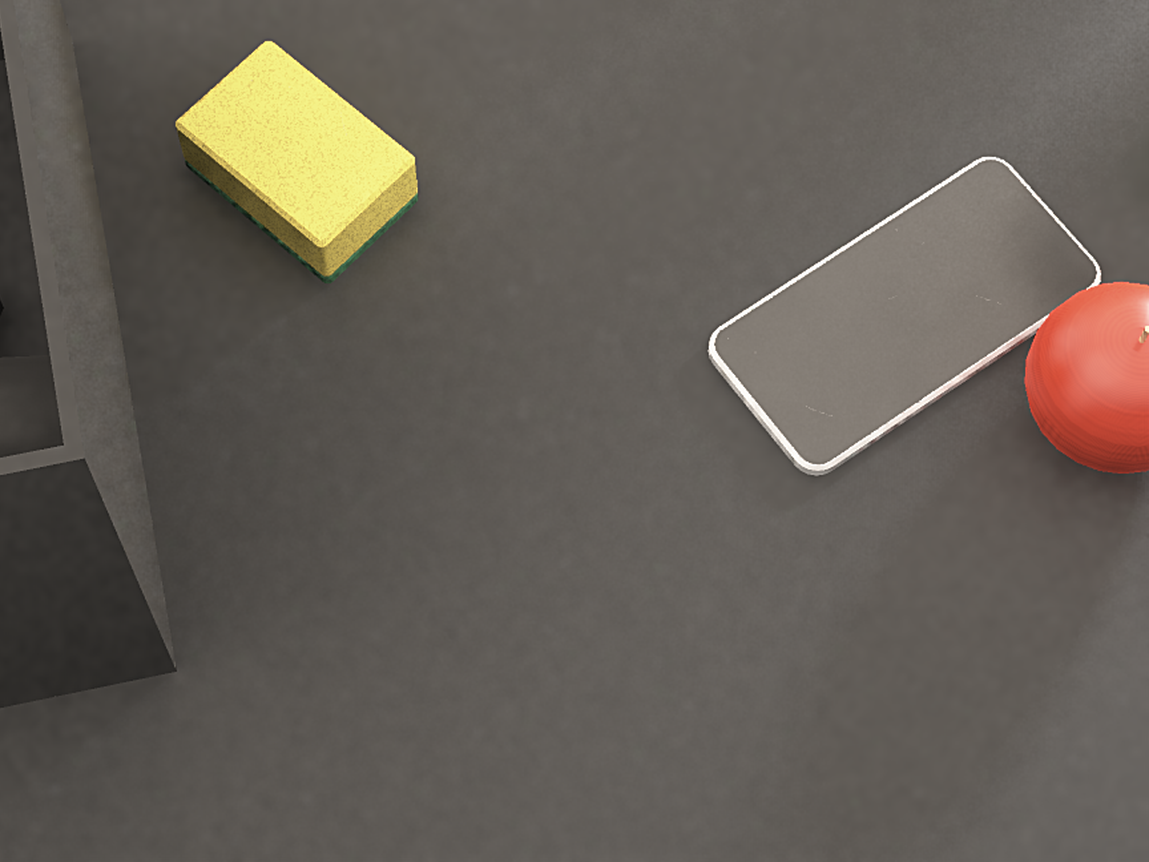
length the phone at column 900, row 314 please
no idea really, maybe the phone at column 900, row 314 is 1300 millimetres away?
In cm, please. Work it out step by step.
Distance ~ 103.5 cm
Opposite edges: (754, 413), (1051, 213)
Span in pixels = sqrt((1051 - 754)**2 + (413 - 213)**2) = 358 px
Focal length ~ 2480 px
True span = distance * span in pixels / focal length = 103.5 * 358 / 2480 = 14.9 cm
